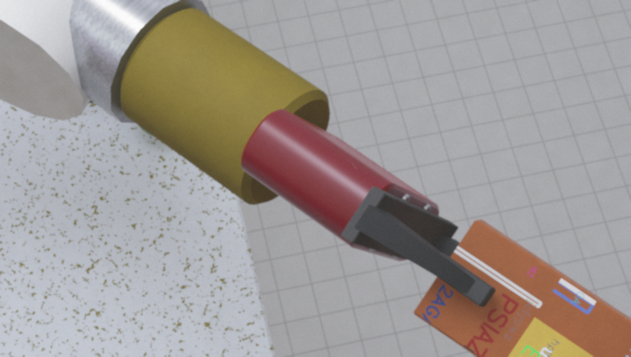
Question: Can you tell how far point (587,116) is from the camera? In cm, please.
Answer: 185

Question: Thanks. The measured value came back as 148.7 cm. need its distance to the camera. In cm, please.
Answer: 148.7

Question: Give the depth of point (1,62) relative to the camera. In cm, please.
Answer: 49.1

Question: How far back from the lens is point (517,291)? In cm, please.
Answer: 40.4

